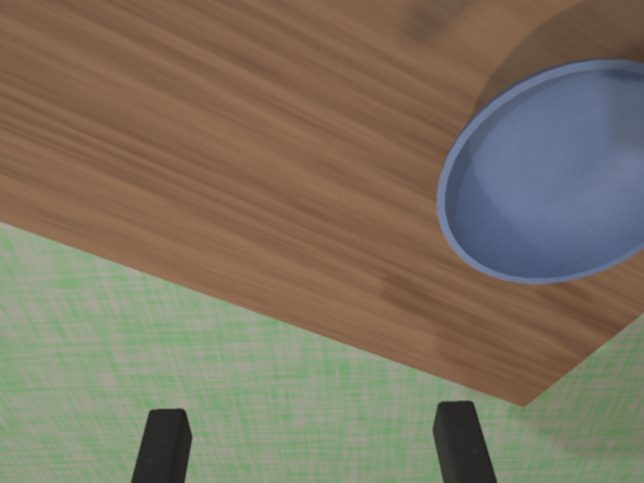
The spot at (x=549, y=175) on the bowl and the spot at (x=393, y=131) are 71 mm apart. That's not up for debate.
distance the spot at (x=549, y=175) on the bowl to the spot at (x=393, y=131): 71 mm
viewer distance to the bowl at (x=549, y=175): 235 mm
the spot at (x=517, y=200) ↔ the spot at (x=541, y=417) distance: 184 mm
